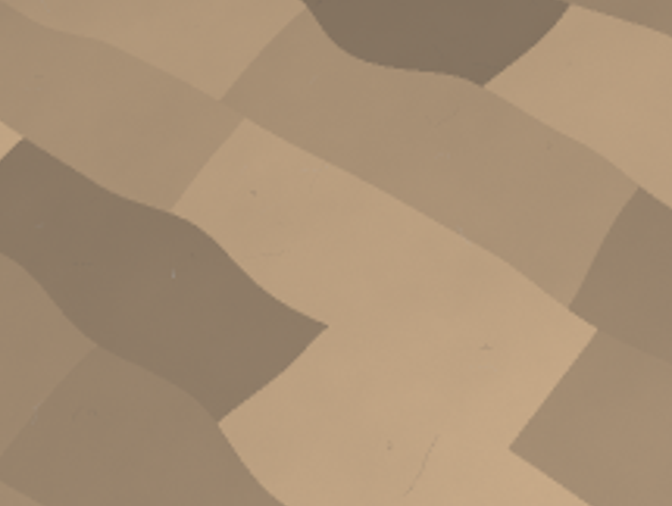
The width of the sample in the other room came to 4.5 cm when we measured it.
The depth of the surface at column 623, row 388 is 26.9 cm.
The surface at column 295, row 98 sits 35.3 cm from the camera.
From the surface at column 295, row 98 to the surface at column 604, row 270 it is 11 cm.
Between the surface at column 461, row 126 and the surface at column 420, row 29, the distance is 4 cm.
